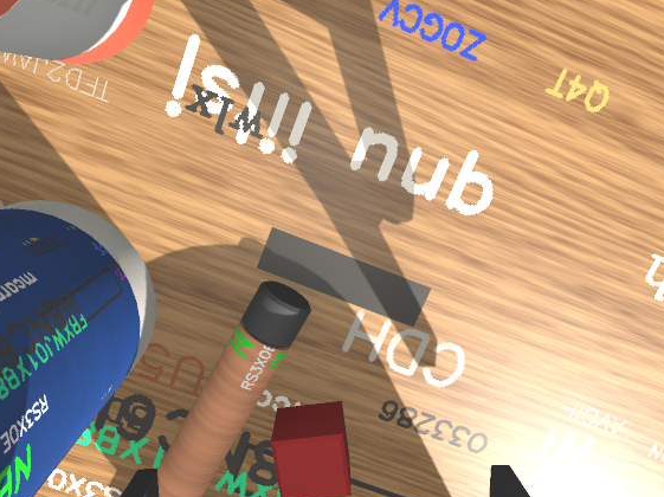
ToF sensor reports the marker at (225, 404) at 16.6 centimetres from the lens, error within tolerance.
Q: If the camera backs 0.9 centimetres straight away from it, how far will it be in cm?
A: 17.5
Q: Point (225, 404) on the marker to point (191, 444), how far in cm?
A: 1.8
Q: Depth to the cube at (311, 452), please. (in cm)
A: 16.5
